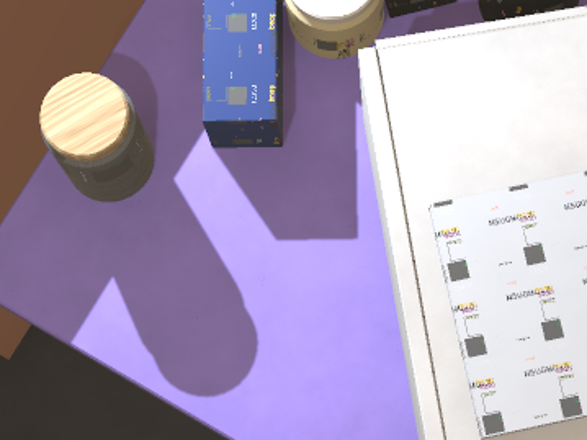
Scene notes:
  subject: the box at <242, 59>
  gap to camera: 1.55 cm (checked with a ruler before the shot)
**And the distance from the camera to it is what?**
It looks closer to 1.55 m, so I'd double-check that 1.55 cm.

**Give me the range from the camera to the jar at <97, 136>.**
1.48 m

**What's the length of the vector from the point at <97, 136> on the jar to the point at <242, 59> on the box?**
0.15 m

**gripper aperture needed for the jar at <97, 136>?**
0.07 m

